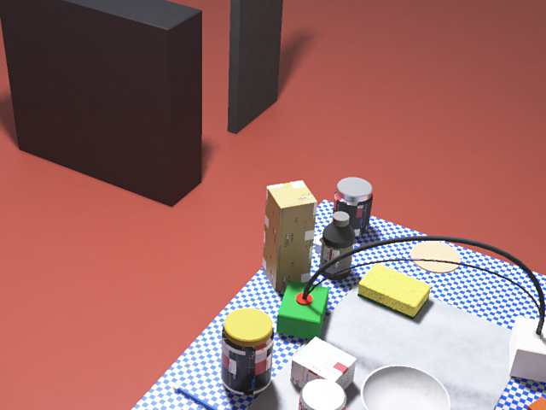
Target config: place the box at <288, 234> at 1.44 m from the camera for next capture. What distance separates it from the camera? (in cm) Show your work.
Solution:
Real size ~ 19.3 cm
Edges: (286, 285), (292, 182)
Size in pixels = sqrt((292 - 286)**2 + (285 - 182)**2) = 103 px
Focal length ~ 840 px
Depth = focal length * real size / size in pixels = 840 * 19.3 / 103 = 157.4 cm
